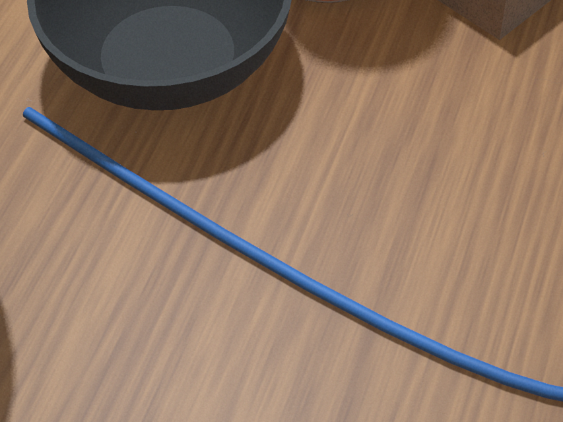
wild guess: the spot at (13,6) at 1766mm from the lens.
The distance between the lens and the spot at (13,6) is 576mm.
